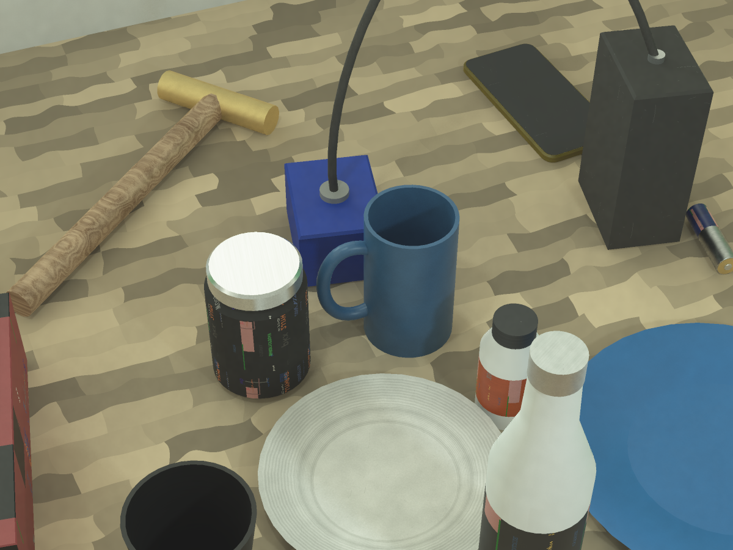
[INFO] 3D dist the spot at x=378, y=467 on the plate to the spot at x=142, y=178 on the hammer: 13.3 inches
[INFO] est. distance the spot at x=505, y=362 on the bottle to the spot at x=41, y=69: 22.8 inches
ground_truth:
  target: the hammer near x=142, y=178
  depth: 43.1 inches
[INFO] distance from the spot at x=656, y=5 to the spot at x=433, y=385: 21.9 inches
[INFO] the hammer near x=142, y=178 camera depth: 43.1 inches
